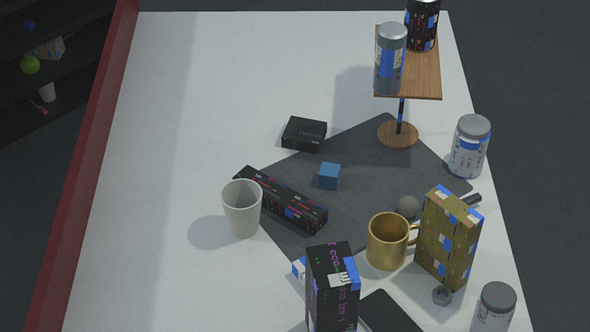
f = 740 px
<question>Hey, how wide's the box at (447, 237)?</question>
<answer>About 4.3 inches across.</answer>
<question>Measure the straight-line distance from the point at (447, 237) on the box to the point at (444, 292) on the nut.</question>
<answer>That's roughly 4.7 inches.</answer>
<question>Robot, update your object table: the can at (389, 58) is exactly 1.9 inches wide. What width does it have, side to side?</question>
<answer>1.9 inches, as you mentioned.</answer>
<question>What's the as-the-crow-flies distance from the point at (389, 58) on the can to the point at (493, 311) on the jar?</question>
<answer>It comes to 17.4 inches.</answer>
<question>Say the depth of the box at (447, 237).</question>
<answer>Depth: 46.1 inches.</answer>
